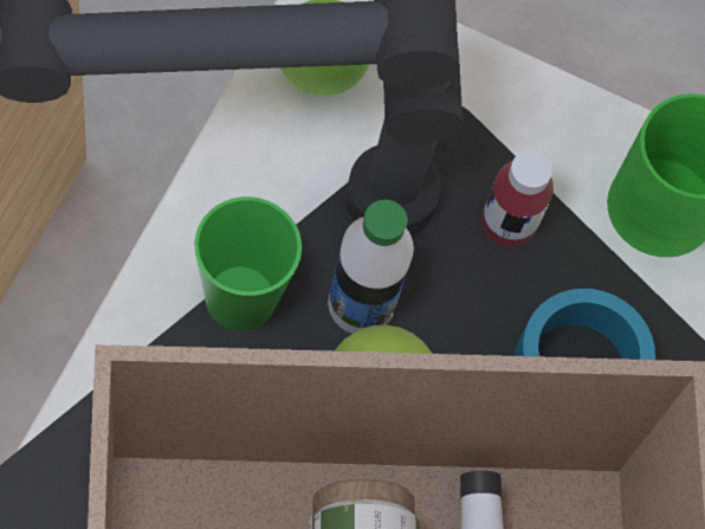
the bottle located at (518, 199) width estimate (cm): 4
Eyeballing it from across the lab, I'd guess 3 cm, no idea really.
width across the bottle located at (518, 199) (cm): 4
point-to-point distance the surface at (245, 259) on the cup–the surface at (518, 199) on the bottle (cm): 21
